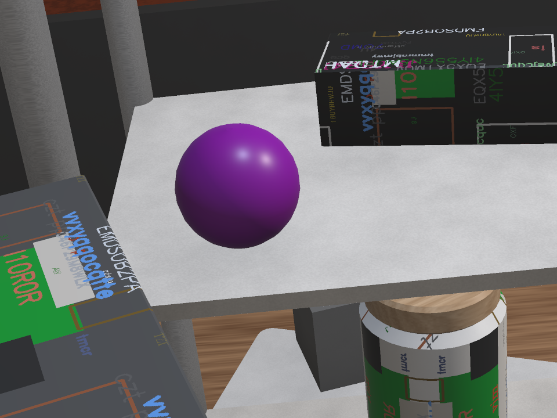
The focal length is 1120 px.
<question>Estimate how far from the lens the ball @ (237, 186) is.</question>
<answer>0.396 m</answer>
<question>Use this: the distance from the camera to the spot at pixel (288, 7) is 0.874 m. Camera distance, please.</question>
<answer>0.874 m</answer>
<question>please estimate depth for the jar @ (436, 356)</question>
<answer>0.507 m</answer>
